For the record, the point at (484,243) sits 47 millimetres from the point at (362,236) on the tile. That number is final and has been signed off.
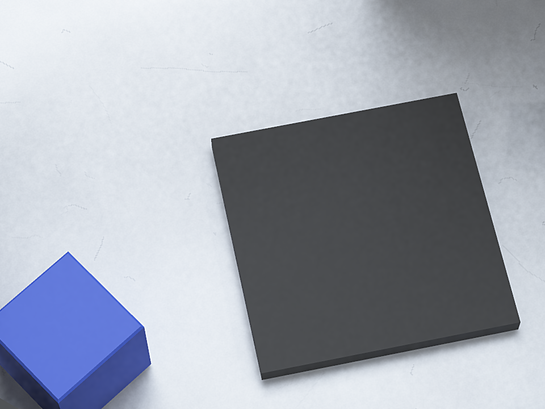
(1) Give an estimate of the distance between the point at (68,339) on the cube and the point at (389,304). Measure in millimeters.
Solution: 125 millimetres
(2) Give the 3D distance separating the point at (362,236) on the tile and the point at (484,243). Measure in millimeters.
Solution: 47 millimetres
